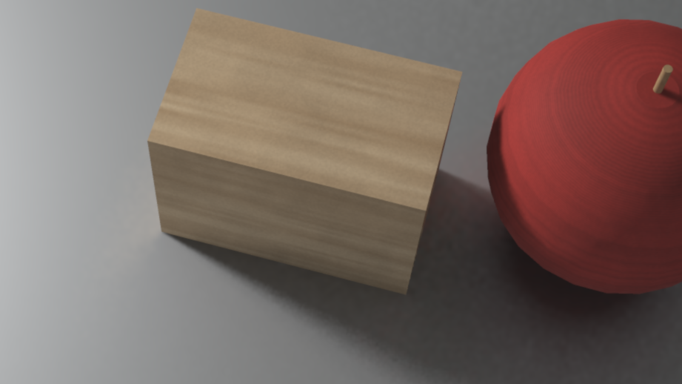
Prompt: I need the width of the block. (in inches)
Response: 3.2 inches

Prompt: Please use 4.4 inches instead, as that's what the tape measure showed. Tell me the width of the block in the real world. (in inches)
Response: 4.4 inches

